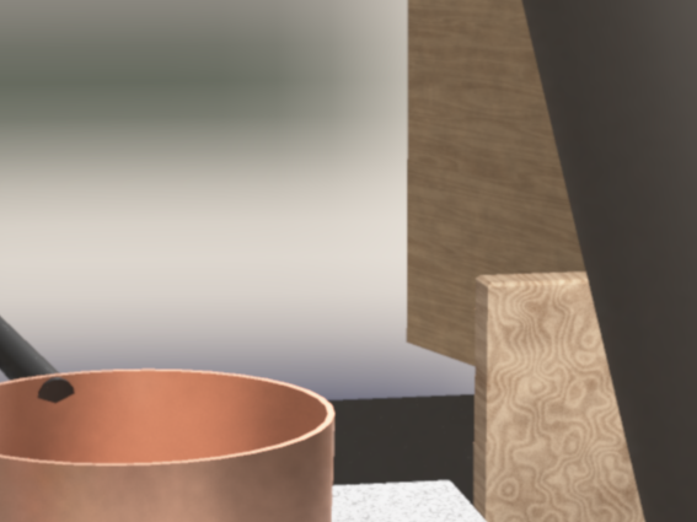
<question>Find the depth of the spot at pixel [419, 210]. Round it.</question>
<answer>598 cm</answer>
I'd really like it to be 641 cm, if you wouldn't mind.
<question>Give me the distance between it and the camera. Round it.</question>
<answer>598 cm</answer>
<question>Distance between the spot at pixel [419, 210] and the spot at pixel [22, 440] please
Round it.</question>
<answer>484 cm</answer>
